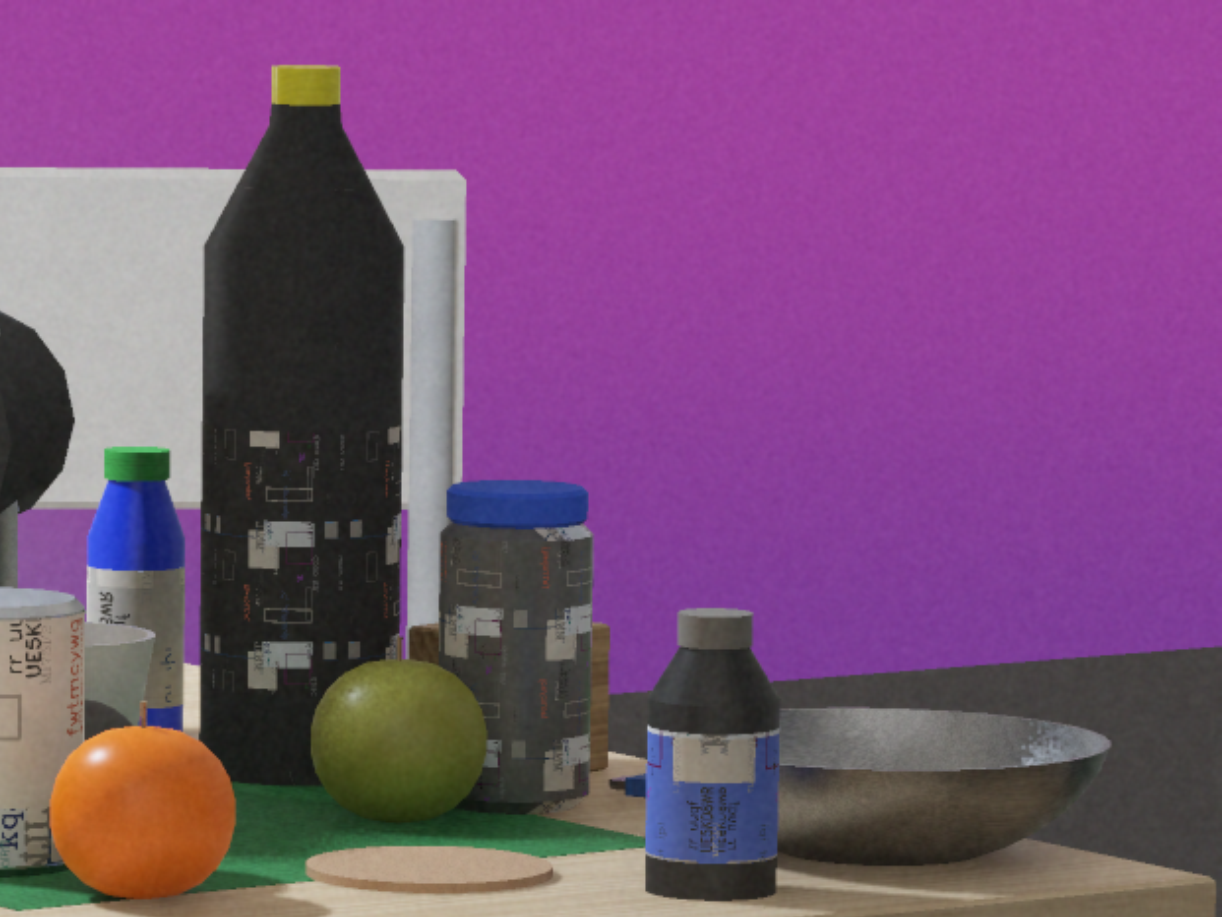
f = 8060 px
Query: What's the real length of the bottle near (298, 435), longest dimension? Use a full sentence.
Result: The span of the bottle near (298, 435) along its longest direction is 1 foot.
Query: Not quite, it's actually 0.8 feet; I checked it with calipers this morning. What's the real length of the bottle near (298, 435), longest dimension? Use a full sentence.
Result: The true length of the bottle near (298, 435), not its pixel size, is 0.8 feet.
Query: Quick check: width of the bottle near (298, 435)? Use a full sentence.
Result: The bottle near (298, 435) measures 0.2 feet across.
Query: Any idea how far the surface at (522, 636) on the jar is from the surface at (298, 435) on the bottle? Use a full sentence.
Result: Measured point to point, the surface at (522, 636) on the jar and the surface at (298, 435) on the bottle are 0.4 feet apart.
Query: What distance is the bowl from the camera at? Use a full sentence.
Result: The bowl sits 8.3 feet from the camera.
